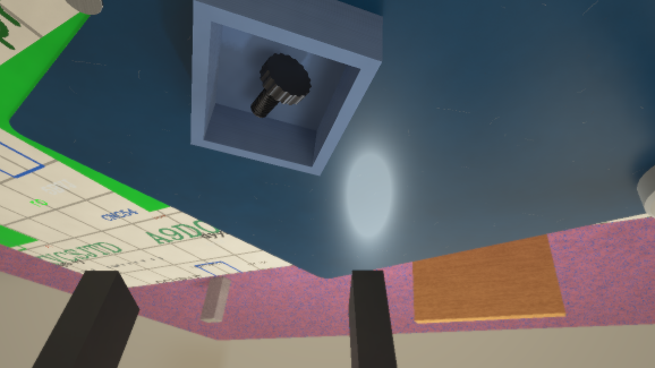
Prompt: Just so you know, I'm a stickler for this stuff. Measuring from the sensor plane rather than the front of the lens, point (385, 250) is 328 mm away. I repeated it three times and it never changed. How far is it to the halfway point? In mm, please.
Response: 164 mm.

